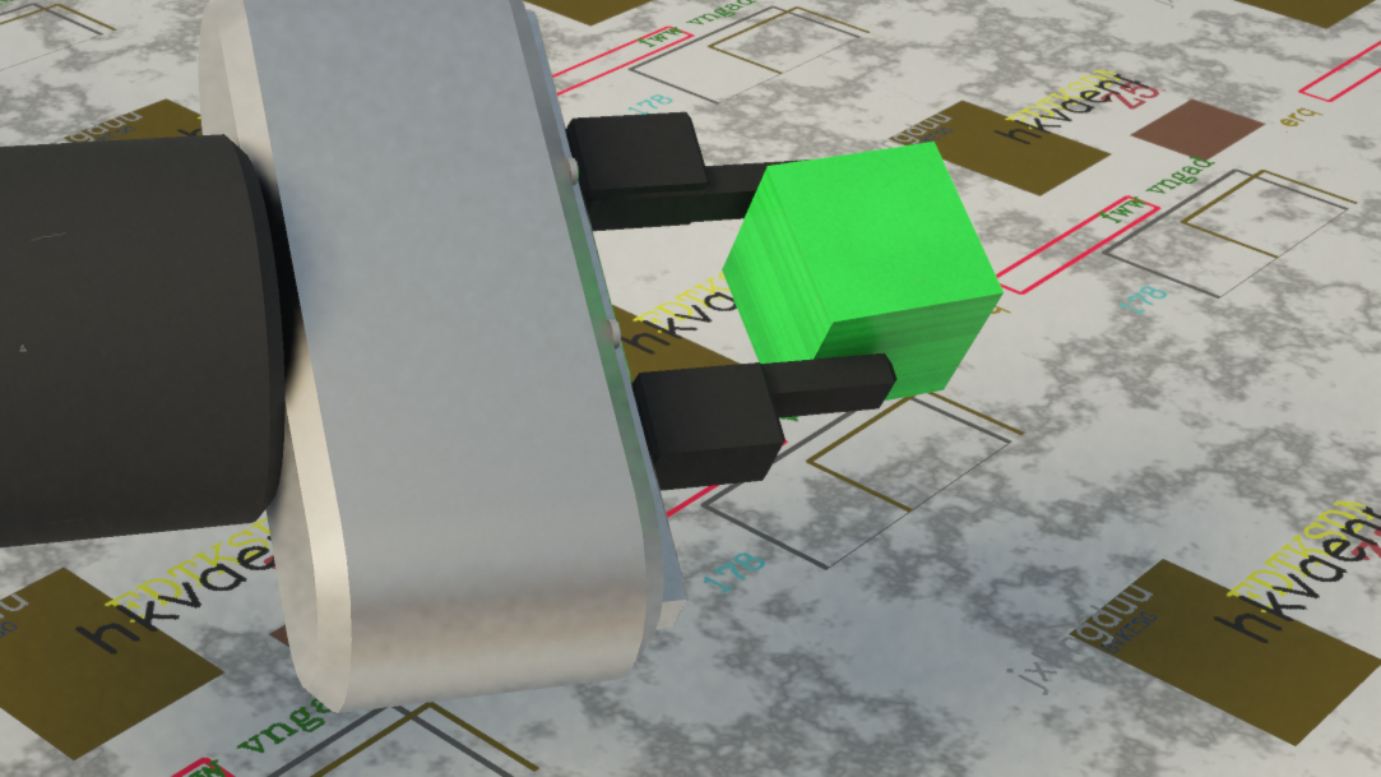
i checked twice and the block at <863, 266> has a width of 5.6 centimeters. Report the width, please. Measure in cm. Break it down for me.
Actual size = 5.6 cm (from the question)
So the width is 5.6 cm.
